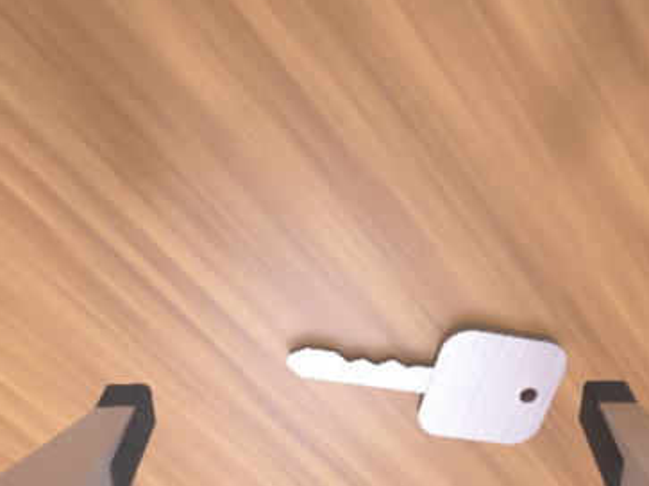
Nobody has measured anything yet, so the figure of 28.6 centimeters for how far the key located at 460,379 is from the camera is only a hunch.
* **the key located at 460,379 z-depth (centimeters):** 15.4
